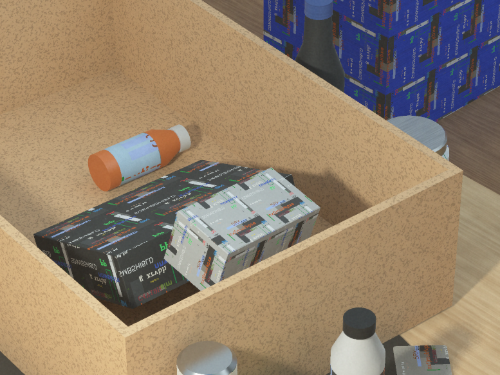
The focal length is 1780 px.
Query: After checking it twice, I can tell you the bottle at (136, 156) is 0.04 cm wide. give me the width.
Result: That 0.04 cm doesn't fit this picture. I'd estimate 0.04 metres.
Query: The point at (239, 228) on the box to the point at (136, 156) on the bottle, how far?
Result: 0.34 metres
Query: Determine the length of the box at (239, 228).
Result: 0.15 metres
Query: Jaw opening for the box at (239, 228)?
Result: 0.08 metres
